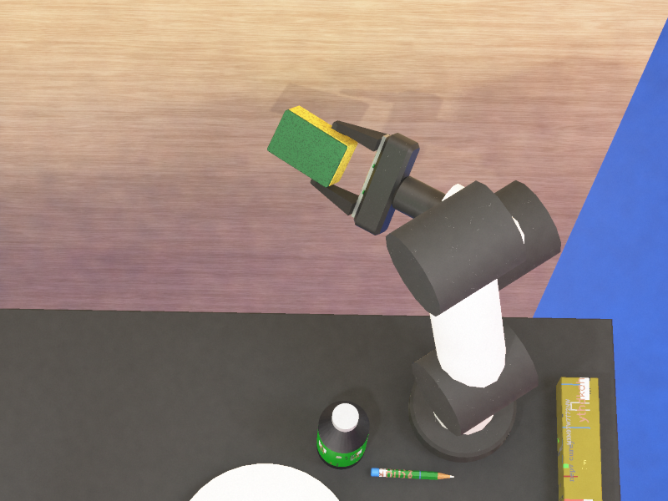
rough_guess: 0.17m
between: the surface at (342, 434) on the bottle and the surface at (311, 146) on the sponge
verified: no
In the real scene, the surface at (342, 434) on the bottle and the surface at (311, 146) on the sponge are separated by 0.33m, point to point.
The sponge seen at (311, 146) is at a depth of 2.05m.
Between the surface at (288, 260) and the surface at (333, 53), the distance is 0.72m.
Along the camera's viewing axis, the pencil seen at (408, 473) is 2.12m out.
